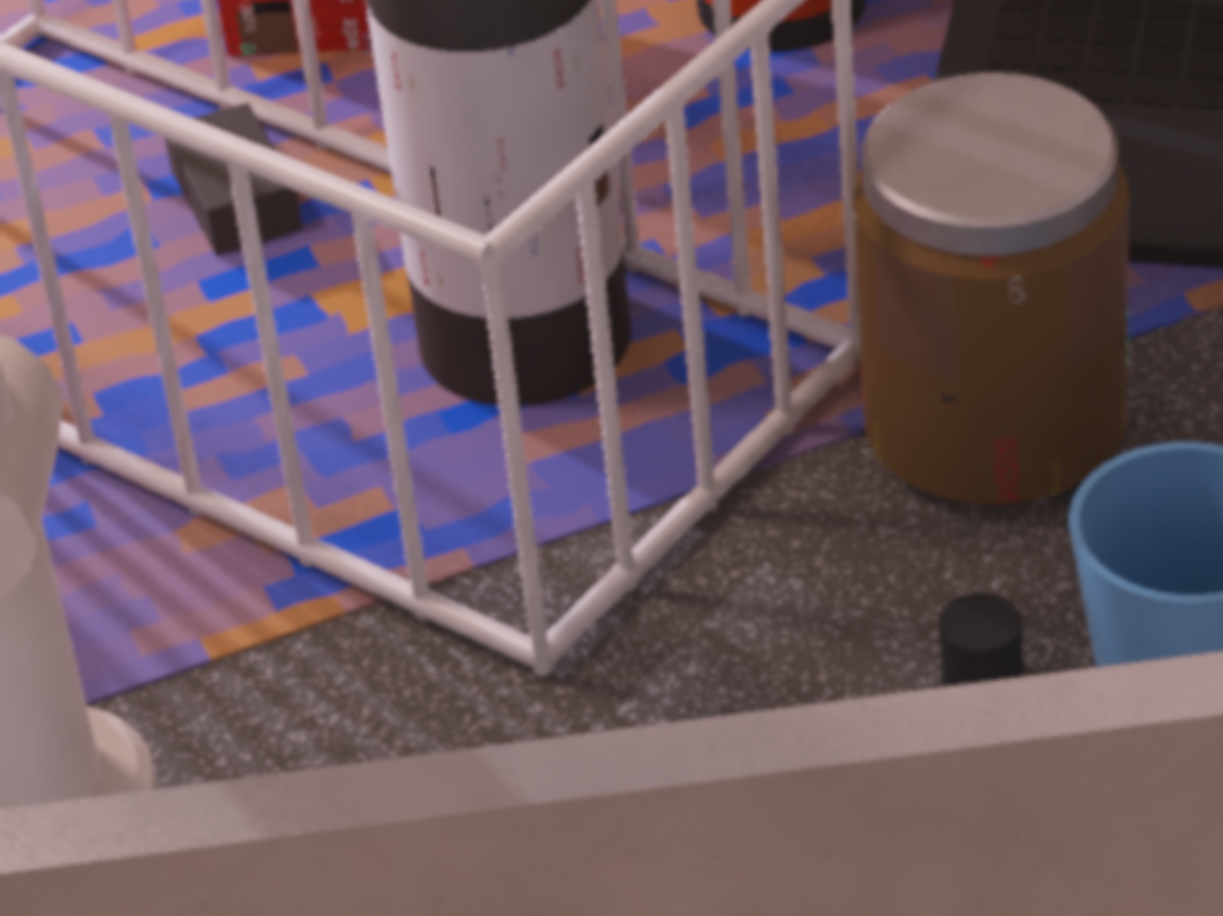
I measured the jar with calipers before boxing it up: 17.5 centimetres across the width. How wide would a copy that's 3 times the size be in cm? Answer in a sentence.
Going by the figure you gave, it's 52.5 centimetres.
